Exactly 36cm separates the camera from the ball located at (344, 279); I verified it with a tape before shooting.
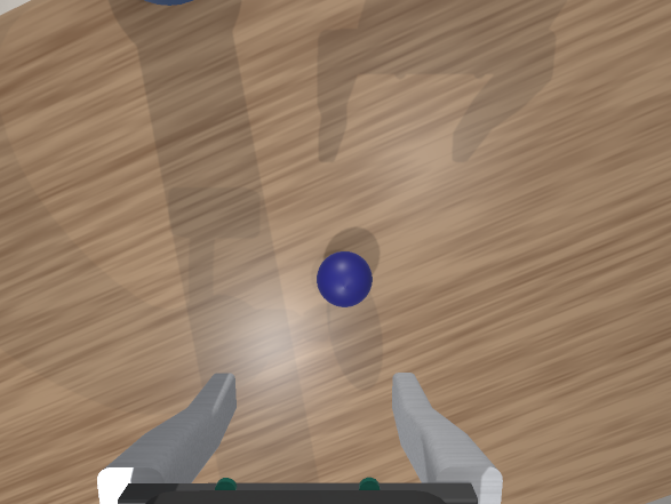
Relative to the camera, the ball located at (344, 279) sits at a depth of 36cm.
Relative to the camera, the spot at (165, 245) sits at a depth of 41.1cm.
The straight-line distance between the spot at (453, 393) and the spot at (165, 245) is 35.2cm.
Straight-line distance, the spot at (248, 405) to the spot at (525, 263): 33.9cm.
